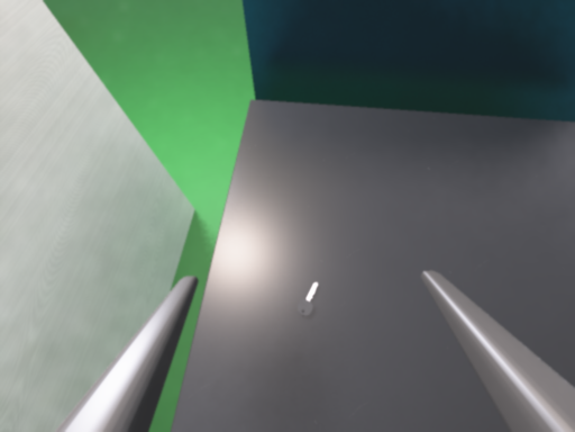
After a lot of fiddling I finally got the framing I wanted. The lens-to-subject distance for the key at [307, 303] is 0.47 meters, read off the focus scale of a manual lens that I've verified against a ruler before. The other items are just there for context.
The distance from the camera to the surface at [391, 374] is 0.42 meters.
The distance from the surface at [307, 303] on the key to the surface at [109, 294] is 0.79 meters.
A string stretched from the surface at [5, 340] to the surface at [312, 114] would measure 0.95 meters.
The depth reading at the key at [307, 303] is 0.47 meters.
